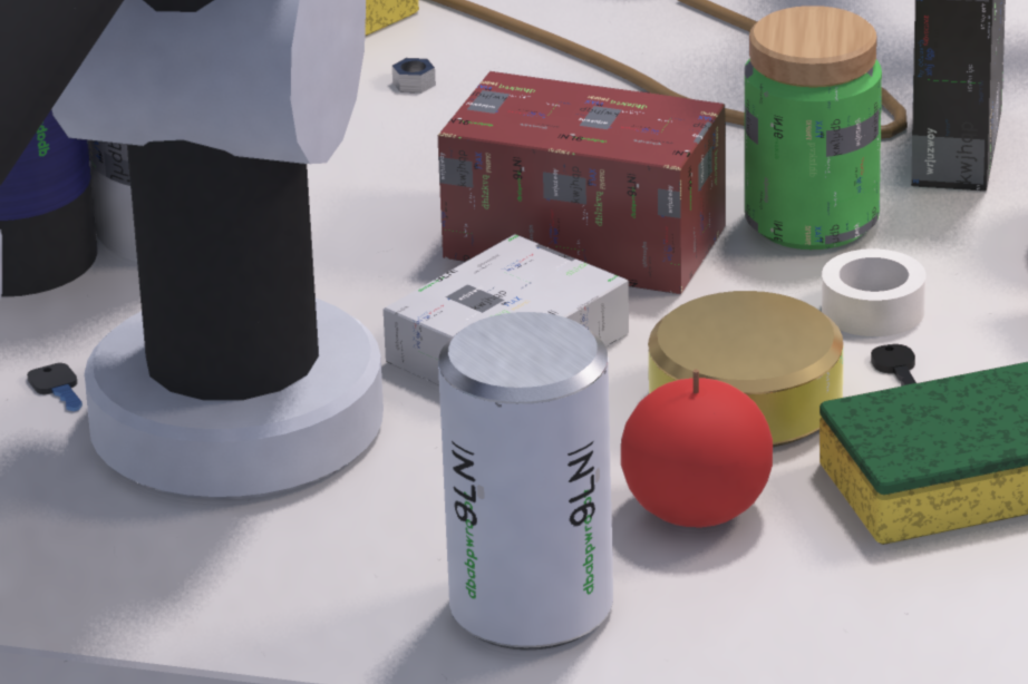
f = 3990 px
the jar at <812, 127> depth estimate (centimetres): 184
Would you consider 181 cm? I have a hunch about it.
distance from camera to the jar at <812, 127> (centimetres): 184
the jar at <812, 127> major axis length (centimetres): 11
